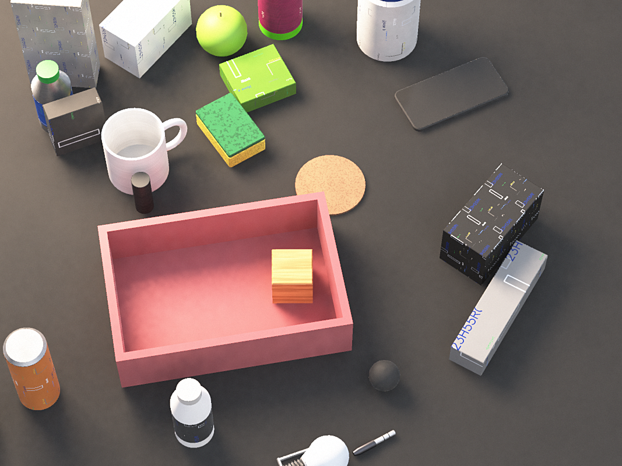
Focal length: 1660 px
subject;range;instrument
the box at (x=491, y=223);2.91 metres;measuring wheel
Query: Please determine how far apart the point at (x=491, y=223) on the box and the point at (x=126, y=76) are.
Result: approx. 0.78 metres
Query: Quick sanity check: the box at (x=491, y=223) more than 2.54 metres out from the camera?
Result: yes
